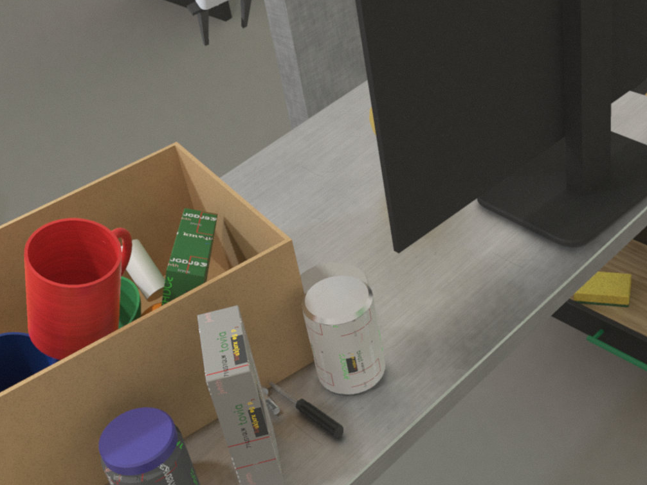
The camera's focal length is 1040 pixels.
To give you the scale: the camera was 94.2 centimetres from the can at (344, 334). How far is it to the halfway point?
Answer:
47.1 centimetres
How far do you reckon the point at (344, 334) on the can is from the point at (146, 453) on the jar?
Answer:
20.7 centimetres
